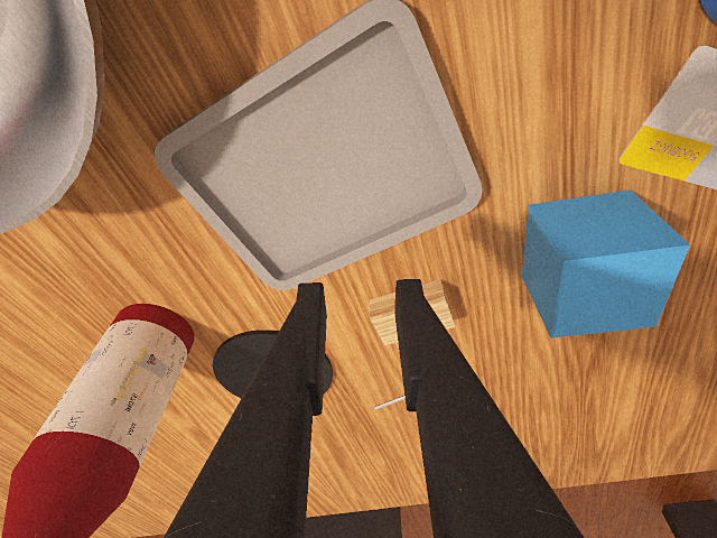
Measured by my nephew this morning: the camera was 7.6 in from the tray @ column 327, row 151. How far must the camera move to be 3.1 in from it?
It works out to 4.5 in.

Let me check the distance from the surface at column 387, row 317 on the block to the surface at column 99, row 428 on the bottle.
Straight line: 6.4 in.

